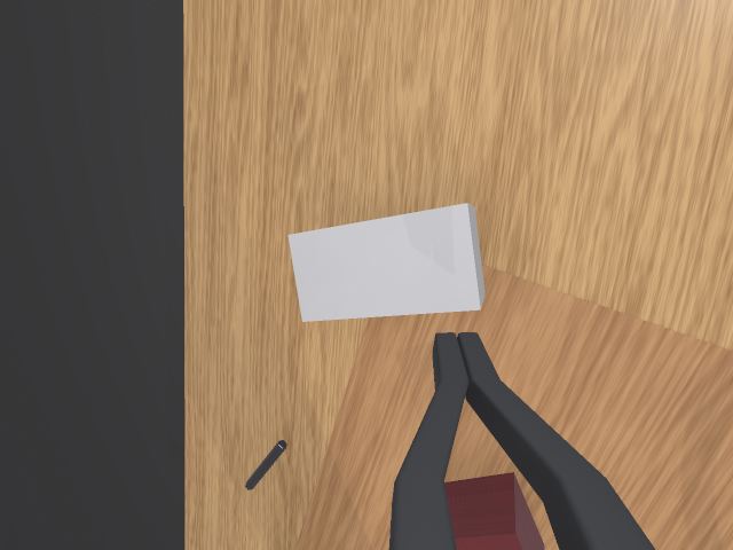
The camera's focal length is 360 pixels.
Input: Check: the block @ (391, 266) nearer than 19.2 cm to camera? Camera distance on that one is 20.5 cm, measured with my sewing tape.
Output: no
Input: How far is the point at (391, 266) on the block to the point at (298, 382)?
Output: about 14.9 cm
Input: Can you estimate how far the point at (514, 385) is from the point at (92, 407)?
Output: about 217.8 cm
